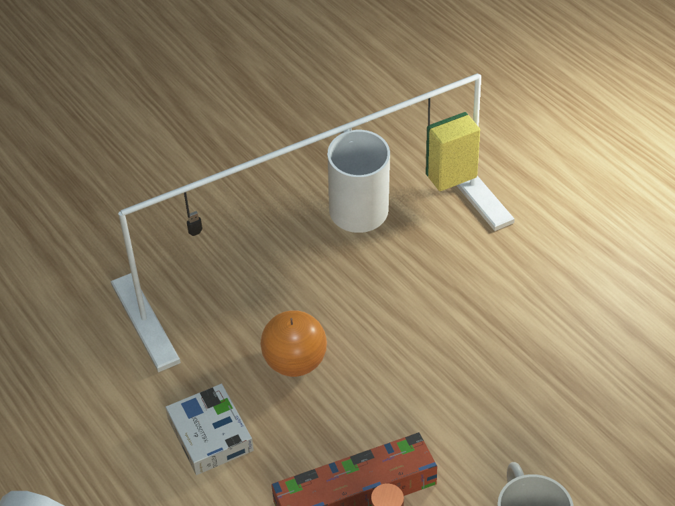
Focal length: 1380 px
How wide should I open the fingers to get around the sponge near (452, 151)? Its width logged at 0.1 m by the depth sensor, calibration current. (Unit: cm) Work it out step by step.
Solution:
Actual size = 10.0 cm (from the question)
Answer: 10.0 cm
